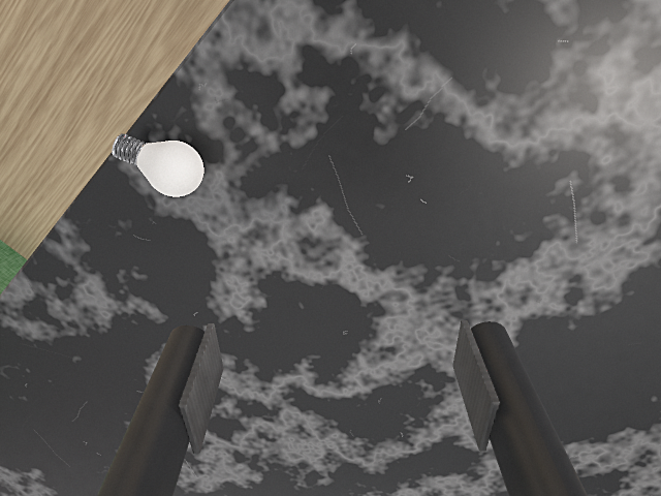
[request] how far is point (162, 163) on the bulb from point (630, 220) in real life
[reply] ~250 millimeters.
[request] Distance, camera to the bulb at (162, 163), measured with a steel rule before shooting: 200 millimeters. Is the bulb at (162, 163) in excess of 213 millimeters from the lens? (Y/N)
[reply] N.
